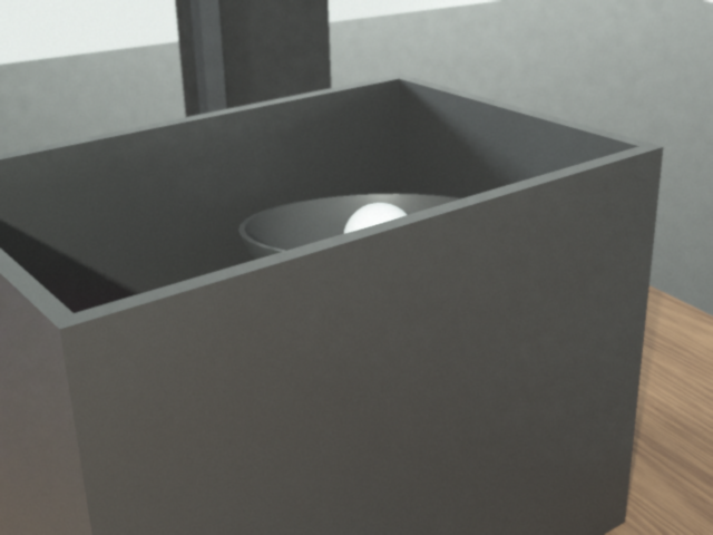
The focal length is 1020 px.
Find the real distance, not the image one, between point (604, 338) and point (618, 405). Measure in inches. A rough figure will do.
2 inches
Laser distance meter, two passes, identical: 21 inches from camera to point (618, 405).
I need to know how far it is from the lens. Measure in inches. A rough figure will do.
21 inches
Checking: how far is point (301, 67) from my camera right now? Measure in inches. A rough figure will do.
109 inches
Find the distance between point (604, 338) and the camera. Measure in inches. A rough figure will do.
20 inches
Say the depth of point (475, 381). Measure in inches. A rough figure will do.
18 inches
